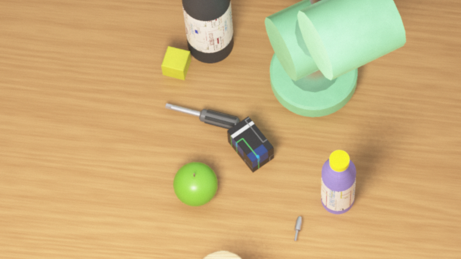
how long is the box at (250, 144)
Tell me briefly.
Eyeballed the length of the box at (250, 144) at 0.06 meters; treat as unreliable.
around 0.08 meters
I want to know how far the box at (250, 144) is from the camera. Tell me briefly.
About 2.78 meters from the camera.
